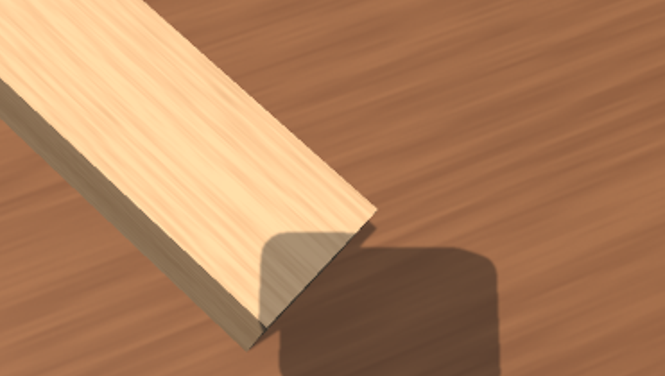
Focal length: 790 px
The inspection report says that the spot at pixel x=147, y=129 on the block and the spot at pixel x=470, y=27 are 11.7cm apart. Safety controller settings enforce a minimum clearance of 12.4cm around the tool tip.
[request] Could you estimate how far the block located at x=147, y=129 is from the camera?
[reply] 17.7cm.
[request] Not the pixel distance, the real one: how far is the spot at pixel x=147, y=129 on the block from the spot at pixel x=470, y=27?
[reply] 11.7cm.
